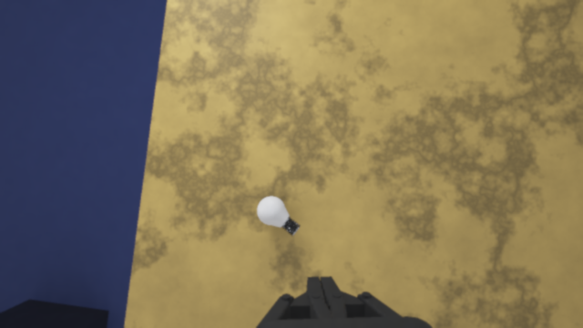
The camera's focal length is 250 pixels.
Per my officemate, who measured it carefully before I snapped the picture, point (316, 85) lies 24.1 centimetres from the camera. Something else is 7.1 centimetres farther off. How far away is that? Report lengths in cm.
That comes to 31.2 centimetres.
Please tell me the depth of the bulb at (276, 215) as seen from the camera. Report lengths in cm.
It's 21.5 centimetres away.
